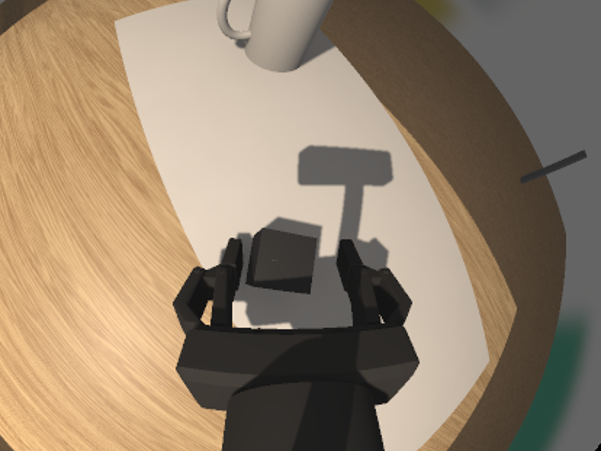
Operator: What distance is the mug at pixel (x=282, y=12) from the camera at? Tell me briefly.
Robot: 15.4 centimetres from the camera.
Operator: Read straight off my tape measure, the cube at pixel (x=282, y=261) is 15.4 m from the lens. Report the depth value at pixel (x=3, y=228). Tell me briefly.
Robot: Approximately 10.4 centimetres.
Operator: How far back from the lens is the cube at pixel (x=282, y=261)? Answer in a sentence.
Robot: Roughly 15.4 centimetres. The 15.4 m figure must have the wrong number or unit.
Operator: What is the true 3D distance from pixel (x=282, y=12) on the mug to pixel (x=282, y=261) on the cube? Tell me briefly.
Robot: About 20.4 centimetres, straight-line.
